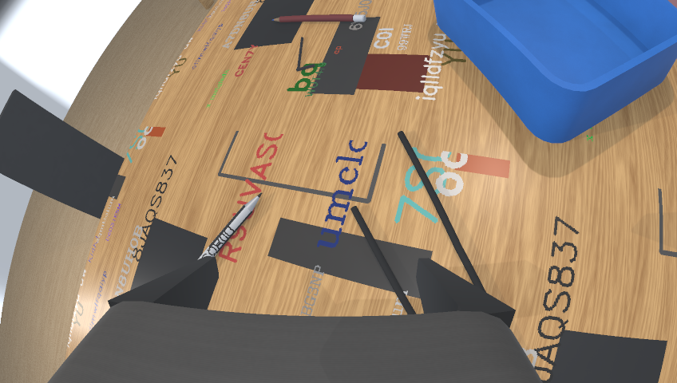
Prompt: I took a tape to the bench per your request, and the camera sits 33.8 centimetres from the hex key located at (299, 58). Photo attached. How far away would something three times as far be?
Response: 101.4 centimetres.

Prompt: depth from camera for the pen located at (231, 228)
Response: 27.5 centimetres.

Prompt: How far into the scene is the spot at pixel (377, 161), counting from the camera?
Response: 26.1 centimetres.

